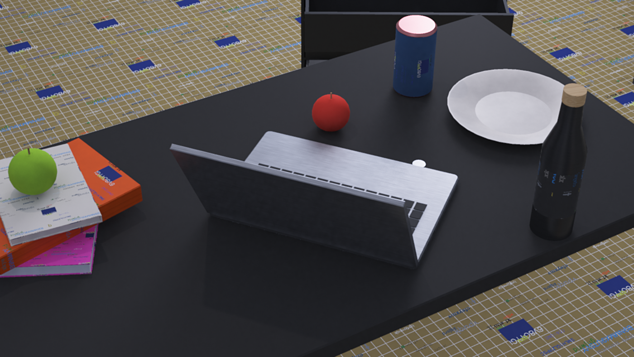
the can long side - 0.13 metres
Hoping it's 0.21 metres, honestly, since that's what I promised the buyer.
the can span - 0.13 metres
